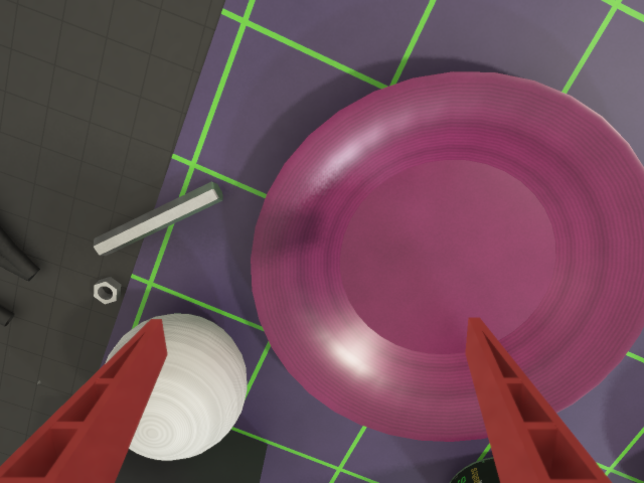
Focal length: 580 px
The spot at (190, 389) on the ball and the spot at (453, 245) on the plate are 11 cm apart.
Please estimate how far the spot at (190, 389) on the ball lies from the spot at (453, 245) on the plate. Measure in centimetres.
That's given as 11 cm.
